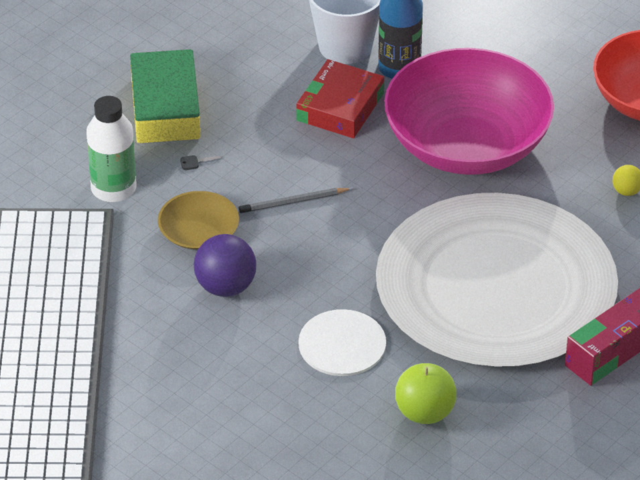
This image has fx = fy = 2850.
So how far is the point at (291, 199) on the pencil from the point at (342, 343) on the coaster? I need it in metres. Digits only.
0.22
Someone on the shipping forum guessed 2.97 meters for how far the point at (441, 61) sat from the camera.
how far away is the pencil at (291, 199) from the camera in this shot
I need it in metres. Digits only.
3.13
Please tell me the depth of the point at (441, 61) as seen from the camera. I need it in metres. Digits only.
3.23
